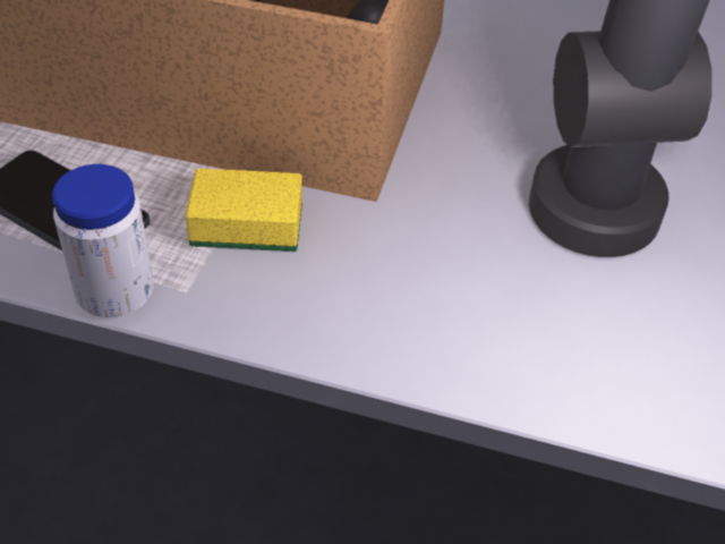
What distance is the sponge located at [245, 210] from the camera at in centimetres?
around 81 centimeters
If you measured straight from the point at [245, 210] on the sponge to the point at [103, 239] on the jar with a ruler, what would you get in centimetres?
around 13.4 centimeters
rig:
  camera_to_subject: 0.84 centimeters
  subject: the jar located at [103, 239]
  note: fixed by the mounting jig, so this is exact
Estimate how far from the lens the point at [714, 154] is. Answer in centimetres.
around 93.1 centimeters
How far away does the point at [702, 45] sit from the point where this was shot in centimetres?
around 74.4 centimeters
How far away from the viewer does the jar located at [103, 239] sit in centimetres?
Roughly 71.1 centimeters. The 0.84 centimeters figure must have the wrong number or unit.
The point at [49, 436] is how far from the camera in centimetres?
around 166.7 centimeters
